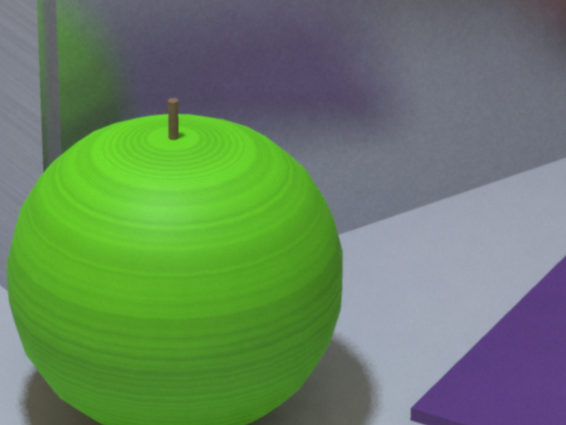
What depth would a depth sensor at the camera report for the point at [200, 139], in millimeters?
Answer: 758
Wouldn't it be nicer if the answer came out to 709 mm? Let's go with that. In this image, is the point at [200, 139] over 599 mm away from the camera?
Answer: yes
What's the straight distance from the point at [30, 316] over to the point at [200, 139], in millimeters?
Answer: 60
